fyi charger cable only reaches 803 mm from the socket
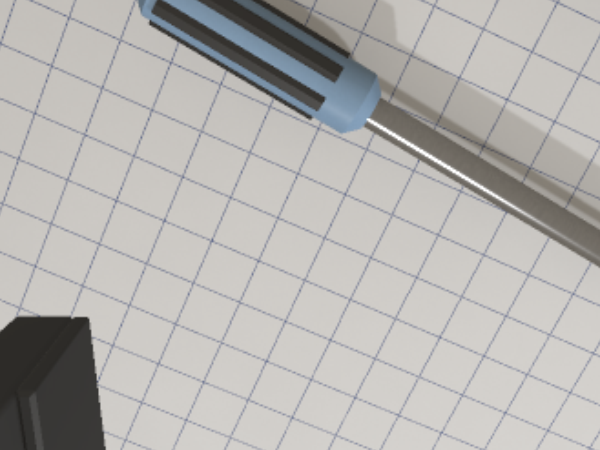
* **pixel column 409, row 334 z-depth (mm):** 242
